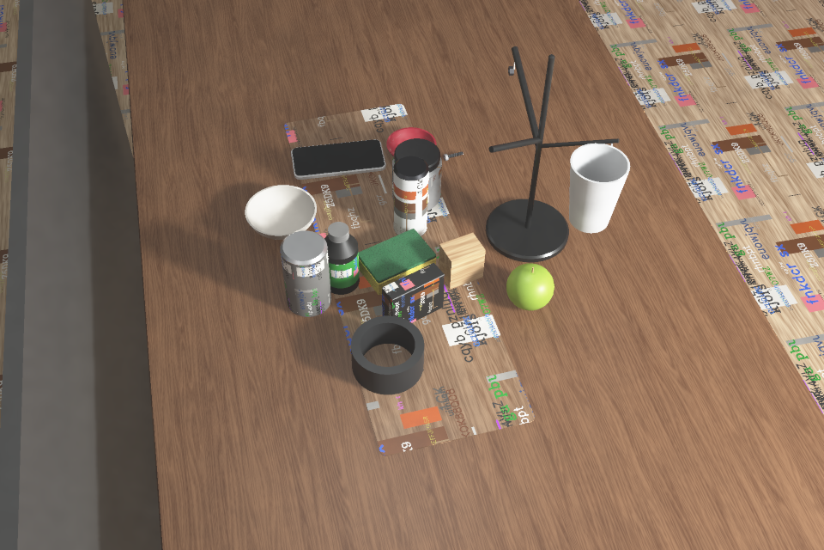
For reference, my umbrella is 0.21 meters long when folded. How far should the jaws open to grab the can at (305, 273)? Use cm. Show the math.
Distance ≈ 141.3 cm
Edge pixels: (283, 276), (329, 270)
Span in the image = sqrt((329 - 283)^2 + (276 - 270)^2) = 46 px
Focal length ≈ 1000 px
Real span = distance * span in the image / focal length = 141.3 * 46 / 1000 = 6.5 cm
